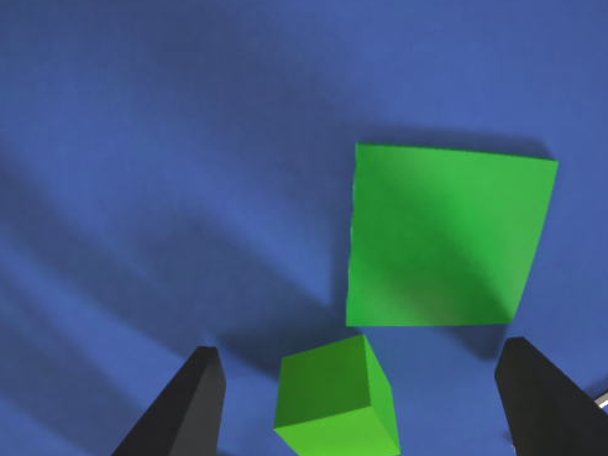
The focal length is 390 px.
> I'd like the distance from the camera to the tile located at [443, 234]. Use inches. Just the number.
3.4
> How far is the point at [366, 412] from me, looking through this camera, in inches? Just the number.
3.3
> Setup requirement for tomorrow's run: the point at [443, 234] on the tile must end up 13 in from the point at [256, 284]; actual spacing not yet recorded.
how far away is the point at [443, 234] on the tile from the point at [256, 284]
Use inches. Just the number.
1.9
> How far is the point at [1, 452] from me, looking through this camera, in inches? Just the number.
7.2
